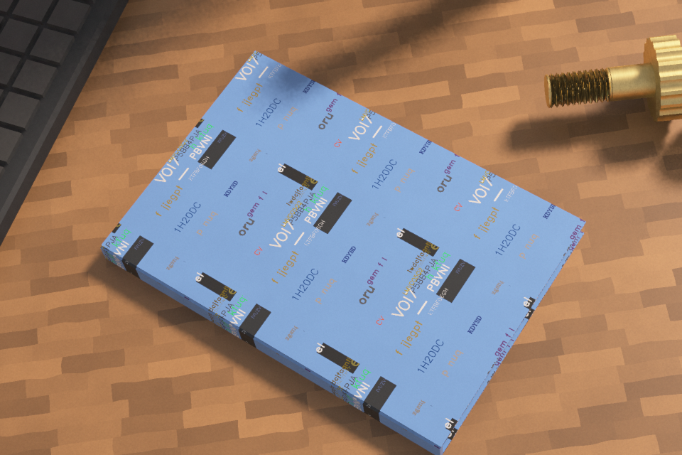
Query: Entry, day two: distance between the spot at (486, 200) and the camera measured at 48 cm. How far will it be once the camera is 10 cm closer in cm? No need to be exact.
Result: 38 cm.
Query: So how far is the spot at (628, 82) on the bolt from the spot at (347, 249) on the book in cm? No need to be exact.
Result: 11 cm.
